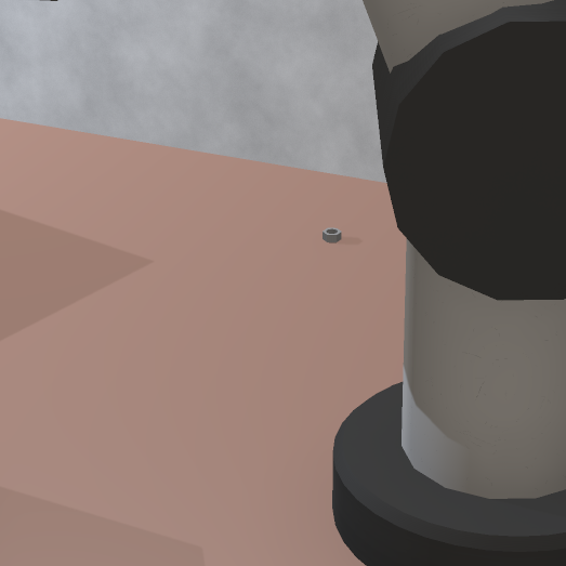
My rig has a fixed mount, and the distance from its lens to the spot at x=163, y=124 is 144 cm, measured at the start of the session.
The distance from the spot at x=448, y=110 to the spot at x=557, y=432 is 14.4 cm.
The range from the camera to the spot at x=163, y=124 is 144 cm.
